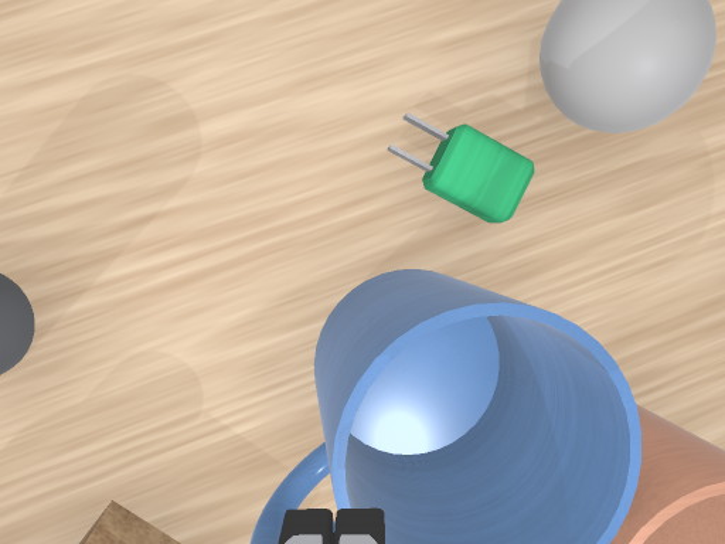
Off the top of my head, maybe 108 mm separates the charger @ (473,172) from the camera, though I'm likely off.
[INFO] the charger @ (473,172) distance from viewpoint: 201 mm
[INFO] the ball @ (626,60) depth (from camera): 174 mm
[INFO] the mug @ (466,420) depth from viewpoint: 227 mm
